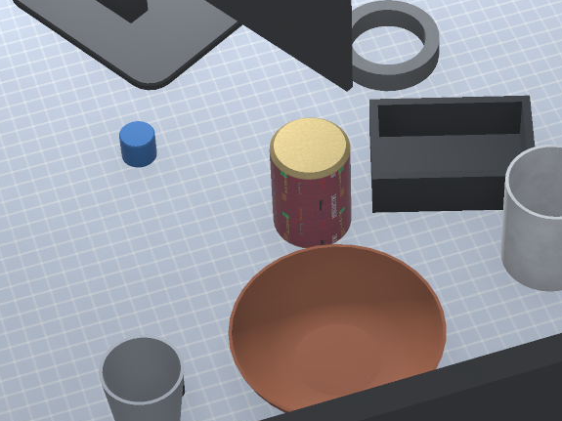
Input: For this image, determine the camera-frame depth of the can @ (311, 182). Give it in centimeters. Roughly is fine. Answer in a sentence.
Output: The camera sees the can @ (311, 182) at a depth of 206 cm.
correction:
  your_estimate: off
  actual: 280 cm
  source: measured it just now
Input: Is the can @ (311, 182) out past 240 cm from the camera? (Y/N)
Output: Y
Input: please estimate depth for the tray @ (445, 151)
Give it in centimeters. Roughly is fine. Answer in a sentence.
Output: Measured from the camera, the tray @ (445, 151) is 300 cm away.
